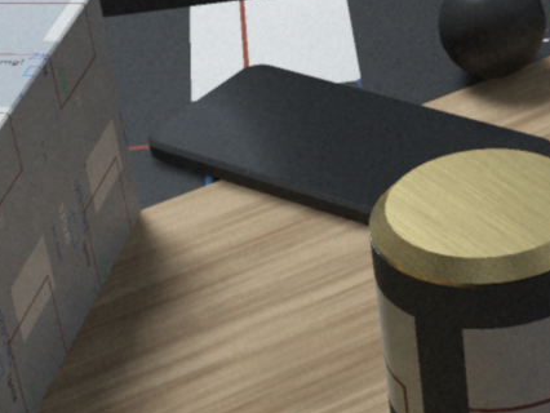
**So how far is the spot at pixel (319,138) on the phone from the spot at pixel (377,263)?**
11.3 in

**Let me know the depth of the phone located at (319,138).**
27.1 in

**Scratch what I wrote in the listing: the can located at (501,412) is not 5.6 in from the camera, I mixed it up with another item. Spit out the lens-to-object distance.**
15.9 in

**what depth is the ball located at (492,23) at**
27.6 in

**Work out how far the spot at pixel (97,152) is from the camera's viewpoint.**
24.8 in

